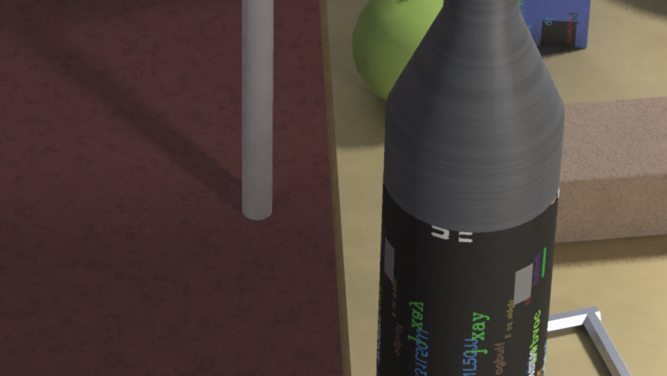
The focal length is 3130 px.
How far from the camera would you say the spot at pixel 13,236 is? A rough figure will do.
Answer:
approx. 2.9 m
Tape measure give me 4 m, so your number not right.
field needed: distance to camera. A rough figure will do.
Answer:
4 m
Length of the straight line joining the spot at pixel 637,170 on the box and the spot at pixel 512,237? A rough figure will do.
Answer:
approx. 0.3 m
